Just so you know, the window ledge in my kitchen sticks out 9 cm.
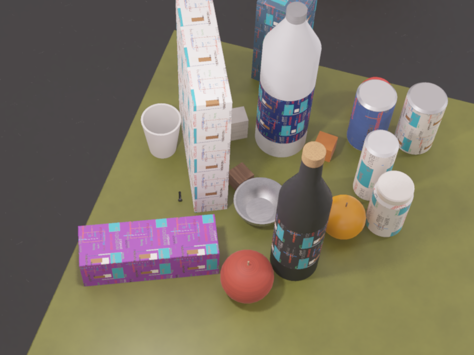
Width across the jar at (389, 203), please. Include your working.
Depth ≈ 134.5 cm
Edge pixels: (371, 196), (408, 210)
Apparent size = √((408 − 371)² + (210 − 196)²) = 40 px
Focal length ≈ 880 px
Actual size = depth × apparent size ÷ focal length = 134.5 × 40 ÷ 880 = 6.1 cm
